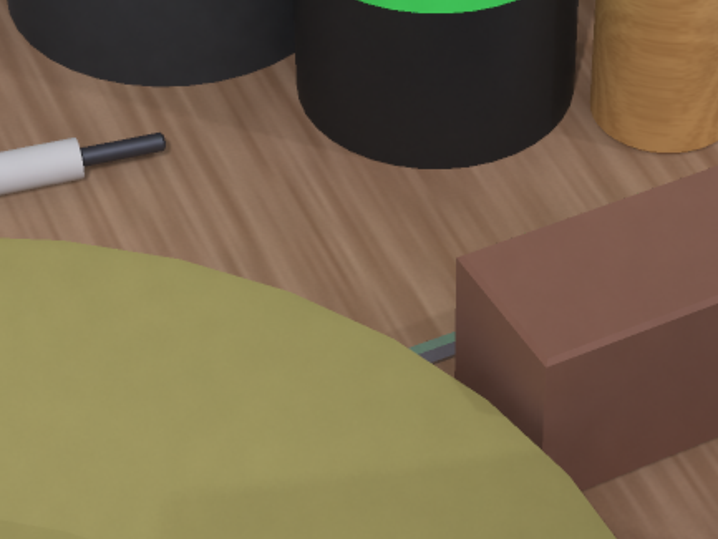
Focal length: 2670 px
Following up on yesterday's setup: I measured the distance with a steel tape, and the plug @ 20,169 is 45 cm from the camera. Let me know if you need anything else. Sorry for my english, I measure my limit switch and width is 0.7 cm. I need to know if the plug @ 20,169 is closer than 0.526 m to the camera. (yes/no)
yes
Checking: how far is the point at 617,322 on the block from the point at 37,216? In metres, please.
~0.114 m
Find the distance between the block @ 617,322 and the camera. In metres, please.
~0.384 m
